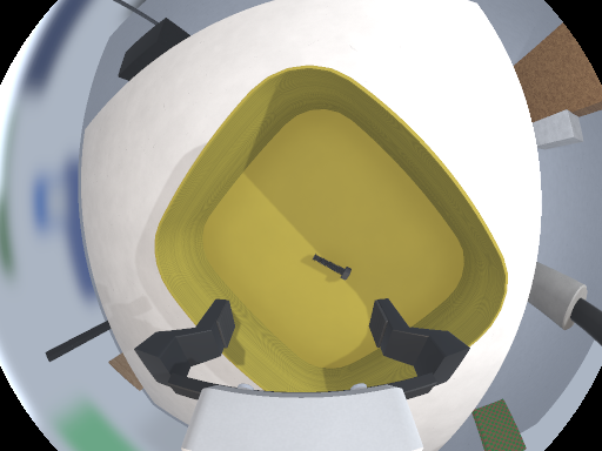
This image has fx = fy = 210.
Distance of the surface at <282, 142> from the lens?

20.6 cm.

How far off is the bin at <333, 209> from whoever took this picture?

20.3 cm.

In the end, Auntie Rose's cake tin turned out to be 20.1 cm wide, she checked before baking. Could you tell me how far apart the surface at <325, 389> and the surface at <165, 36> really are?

194 cm.

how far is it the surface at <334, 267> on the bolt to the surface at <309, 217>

5.6 cm.

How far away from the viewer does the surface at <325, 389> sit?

19.3 cm.

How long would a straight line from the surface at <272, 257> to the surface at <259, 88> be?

16.9 cm.

